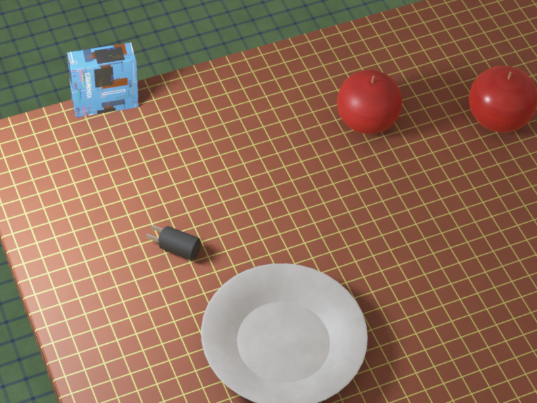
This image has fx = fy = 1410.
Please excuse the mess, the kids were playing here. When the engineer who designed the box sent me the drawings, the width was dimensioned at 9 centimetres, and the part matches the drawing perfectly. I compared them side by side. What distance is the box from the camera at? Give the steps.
True span ≈ 9.0 cm (given)
Edge pixels: (70, 85), (136, 74)
Span in pixels = √((136 − 70)² + (85 − 74)²) = 67 px
Depth = focal length × true span ÷ span in pixels = 1410 × 9.0 ÷ 67 = 189.4 cm
